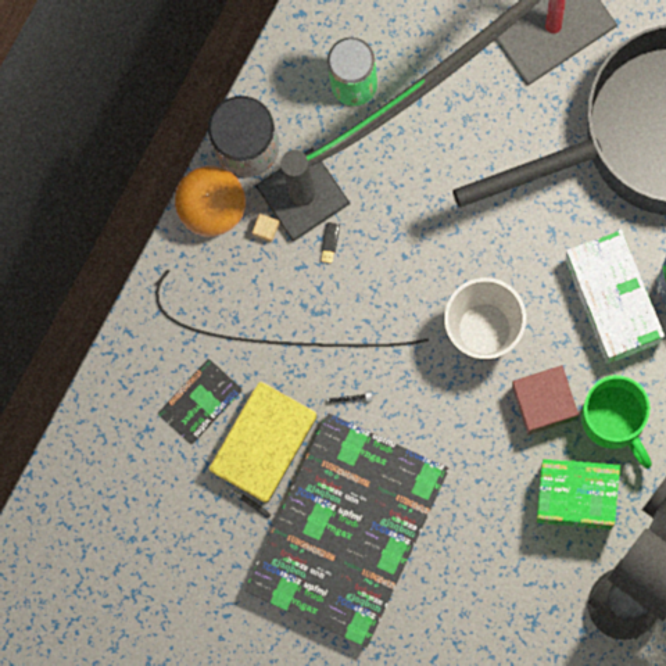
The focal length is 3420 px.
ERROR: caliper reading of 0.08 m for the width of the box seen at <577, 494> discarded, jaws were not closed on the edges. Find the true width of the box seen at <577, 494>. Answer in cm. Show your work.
Depth ≈ 375.1 cm
Edge pixels: (540, 490), (616, 497)
Apparent size = √((616 − 540)² + (497 − 490)²) = 76 px
Real size = depth × apparent size ÷ focal length = 375.1 × 76 ÷ 3420 = 8.3 cm
